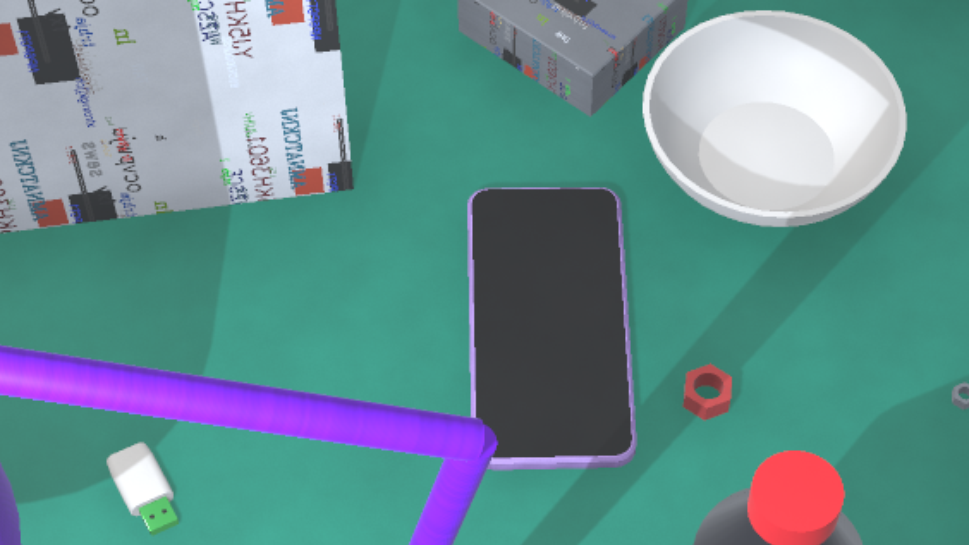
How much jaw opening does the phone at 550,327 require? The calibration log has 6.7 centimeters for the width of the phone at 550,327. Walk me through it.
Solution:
Physical span ≈ 6.7 cm (from the question)
So the width is 6.7 cm.
